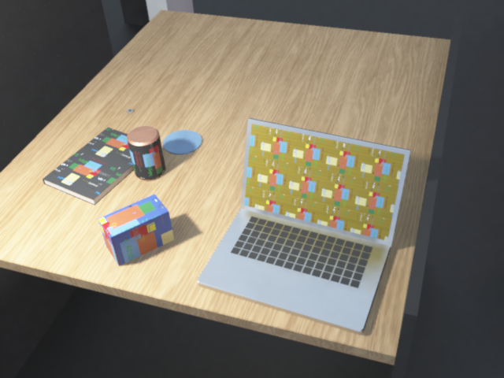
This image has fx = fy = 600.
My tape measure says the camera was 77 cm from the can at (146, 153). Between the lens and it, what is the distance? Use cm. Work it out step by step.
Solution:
Distance from the camera ~ 77.0 cm (as stated)
No estimate is needed, so the answer is 77.0 cm.
